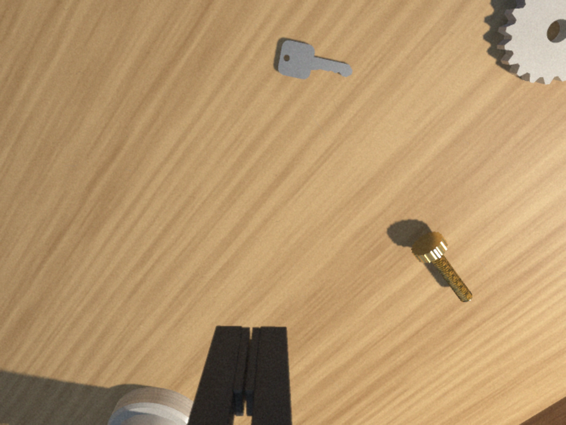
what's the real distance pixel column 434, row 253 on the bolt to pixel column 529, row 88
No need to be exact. Approximately 12cm.
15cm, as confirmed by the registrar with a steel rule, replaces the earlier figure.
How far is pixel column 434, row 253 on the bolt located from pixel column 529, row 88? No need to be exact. 15cm.
